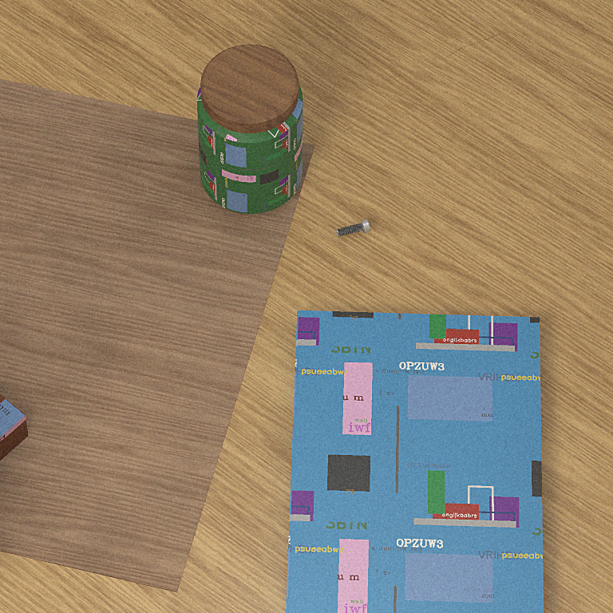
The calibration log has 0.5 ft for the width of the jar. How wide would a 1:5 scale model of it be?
0.1 ft
